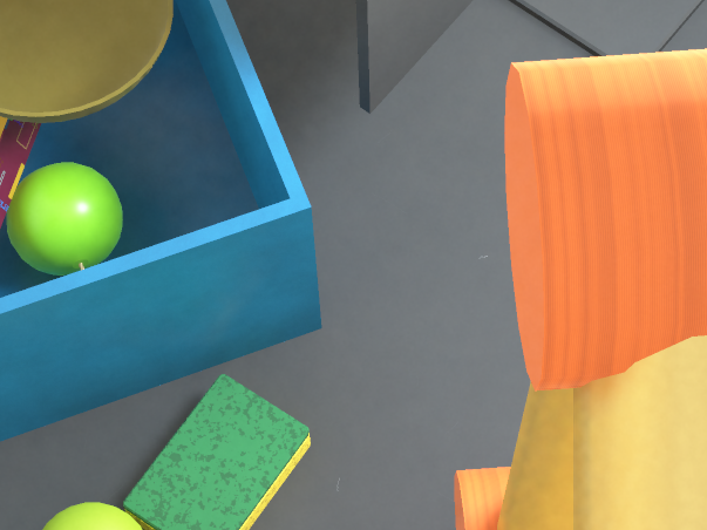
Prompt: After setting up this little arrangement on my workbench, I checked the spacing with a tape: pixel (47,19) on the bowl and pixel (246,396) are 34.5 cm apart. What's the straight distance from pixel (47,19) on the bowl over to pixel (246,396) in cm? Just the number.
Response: 34.5

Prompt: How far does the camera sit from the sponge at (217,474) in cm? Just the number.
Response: 157

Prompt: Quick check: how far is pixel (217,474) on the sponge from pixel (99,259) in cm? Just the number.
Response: 20.9

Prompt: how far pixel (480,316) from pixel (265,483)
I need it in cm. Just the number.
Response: 23.5

